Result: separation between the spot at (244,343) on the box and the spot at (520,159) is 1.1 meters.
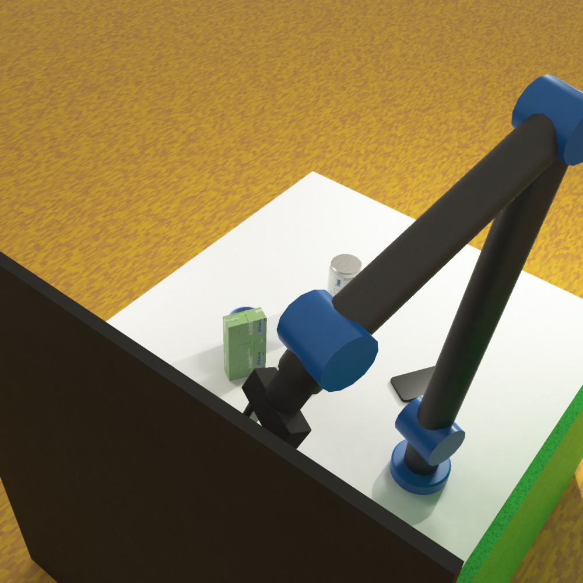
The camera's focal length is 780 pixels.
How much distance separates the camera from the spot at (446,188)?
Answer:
The spot at (446,188) has a depth from the camera of 4.662 meters.
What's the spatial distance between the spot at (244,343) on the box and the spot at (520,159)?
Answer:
The spot at (244,343) on the box and the spot at (520,159) are 1.1 meters apart.
